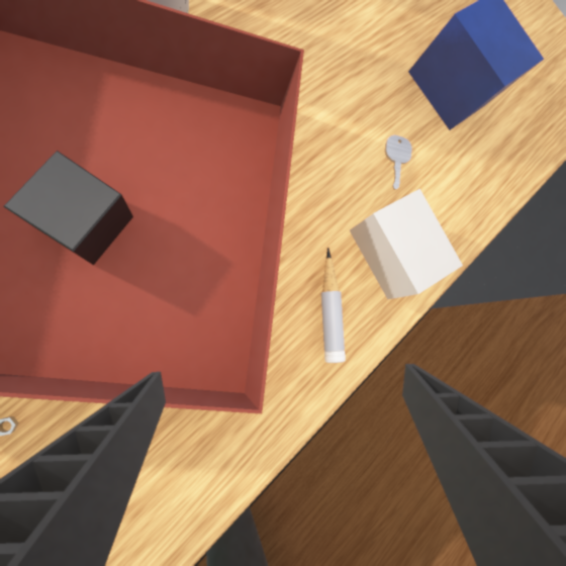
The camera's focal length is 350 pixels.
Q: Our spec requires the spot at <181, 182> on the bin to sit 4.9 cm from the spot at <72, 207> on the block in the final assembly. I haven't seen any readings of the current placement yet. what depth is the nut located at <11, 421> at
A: I'd say 21.7 cm.
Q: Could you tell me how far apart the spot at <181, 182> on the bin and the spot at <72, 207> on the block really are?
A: Approximately 8.4 cm.
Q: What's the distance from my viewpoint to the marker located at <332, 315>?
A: Around 26.8 cm.
